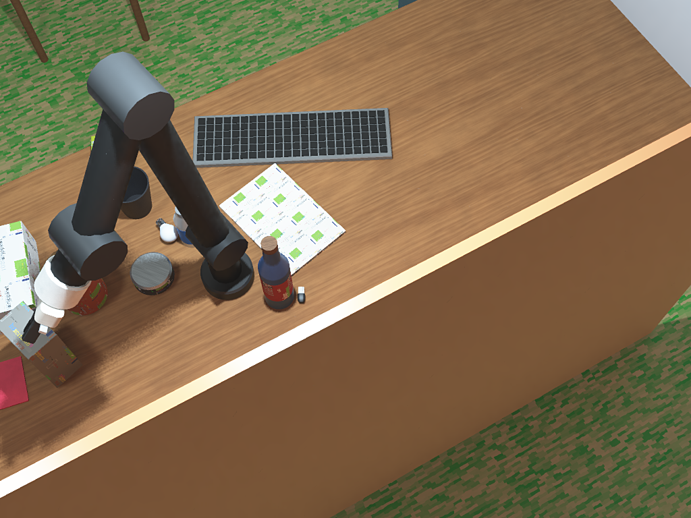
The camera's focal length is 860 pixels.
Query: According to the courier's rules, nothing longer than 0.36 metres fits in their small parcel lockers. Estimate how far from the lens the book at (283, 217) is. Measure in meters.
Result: 1.81
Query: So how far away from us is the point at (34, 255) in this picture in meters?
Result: 1.75
